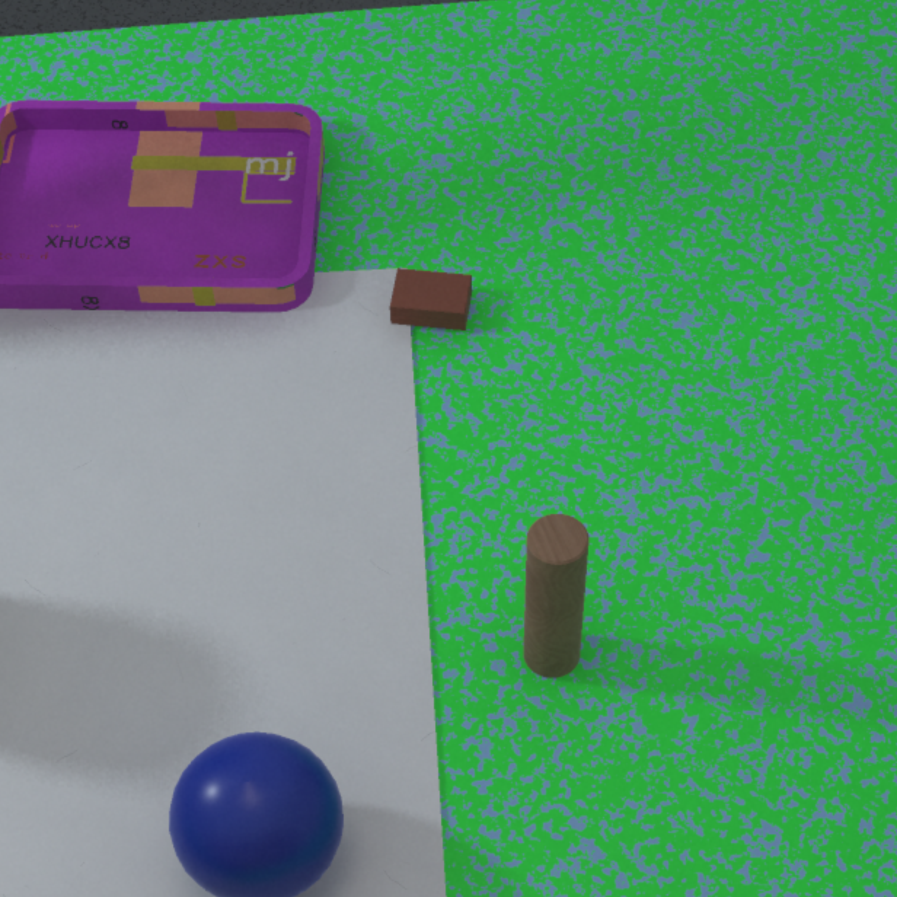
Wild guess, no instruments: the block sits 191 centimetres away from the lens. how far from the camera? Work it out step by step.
Actual size ≈ 3.7 cm
Opposite edges: (392, 295), (469, 302)
Size in the image = sqrt((469 - 392)^2 + (302 - 295)^2) = 77 px
Focal length ≈ 1870 px
Depth = focal length * actual size / size in the image = 1870 * 3.7 / 77 = 89.9 cm
